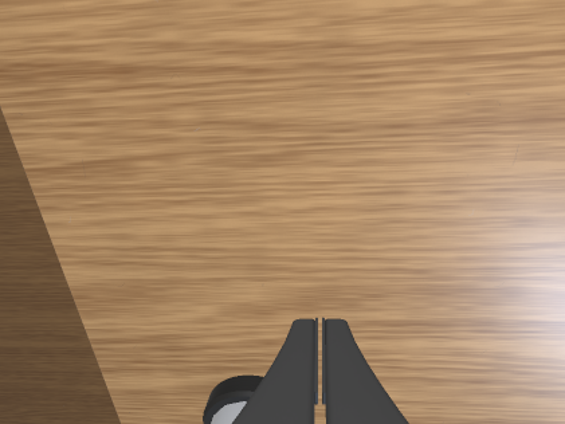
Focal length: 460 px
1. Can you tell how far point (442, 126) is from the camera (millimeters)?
281
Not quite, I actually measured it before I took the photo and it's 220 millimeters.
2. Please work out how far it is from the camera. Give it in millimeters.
220
